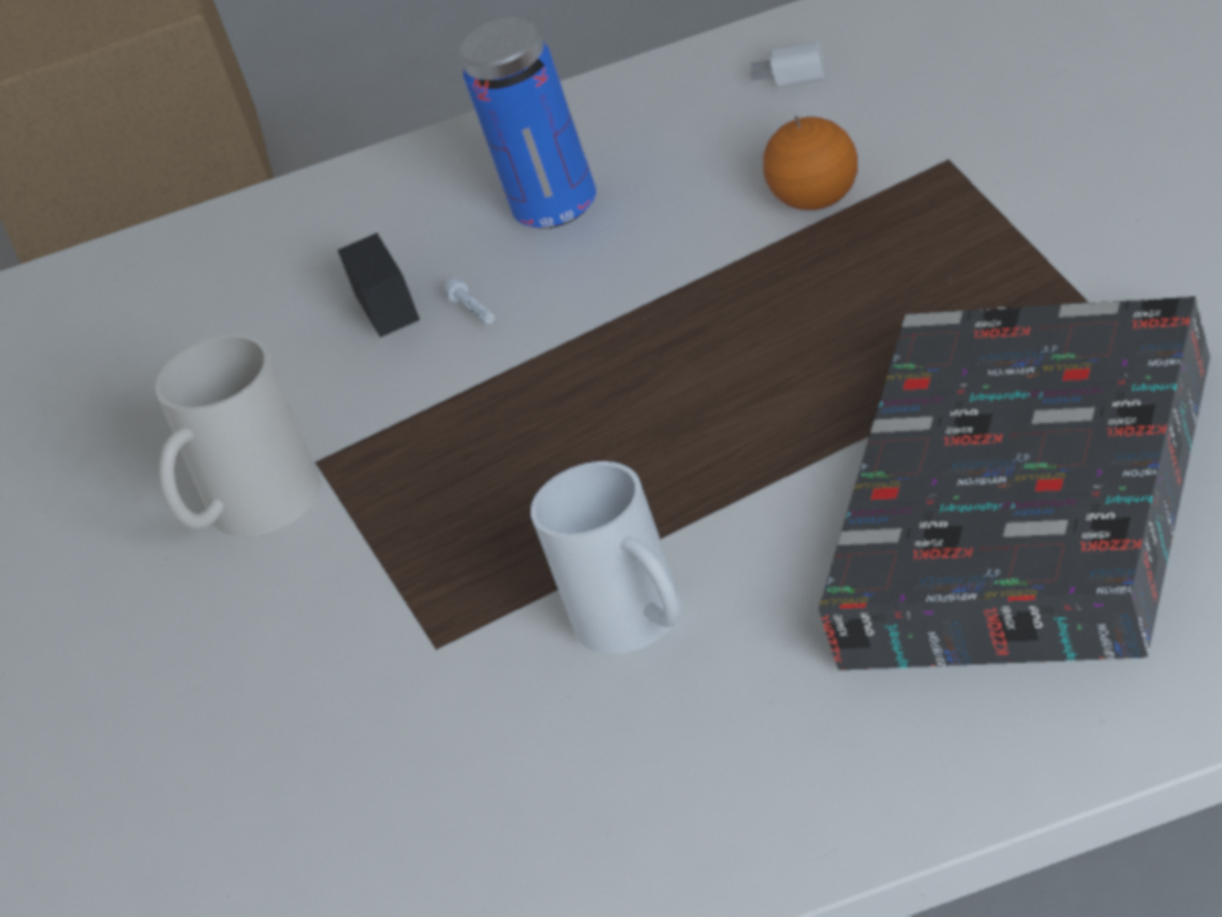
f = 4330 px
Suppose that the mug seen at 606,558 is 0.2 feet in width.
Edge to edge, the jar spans 0.2 feet.
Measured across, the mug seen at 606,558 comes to 0.2 feet.
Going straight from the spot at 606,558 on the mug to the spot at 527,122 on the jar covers 1.4 feet.
